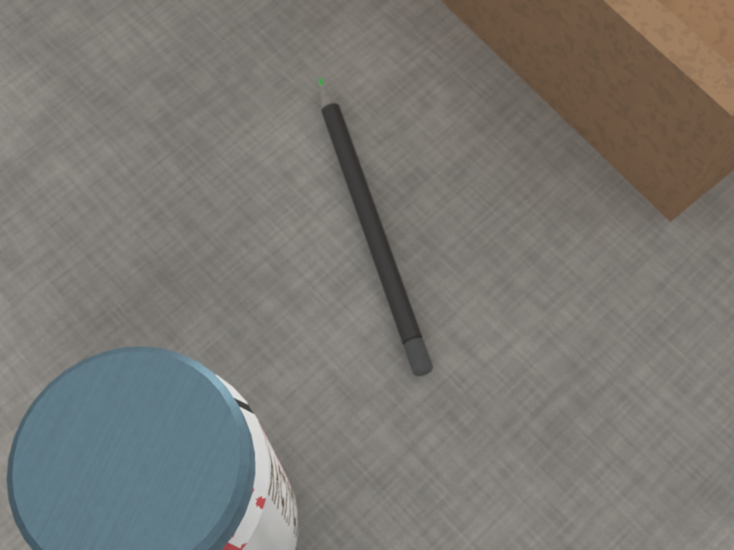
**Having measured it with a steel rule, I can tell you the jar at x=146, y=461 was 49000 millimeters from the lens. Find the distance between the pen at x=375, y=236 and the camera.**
367 millimeters

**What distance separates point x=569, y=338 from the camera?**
358 millimeters

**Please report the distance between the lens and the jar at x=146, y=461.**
About 235 millimeters, going by the photo. Is 49000 millimeters a typo?

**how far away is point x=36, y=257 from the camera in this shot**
375 millimeters

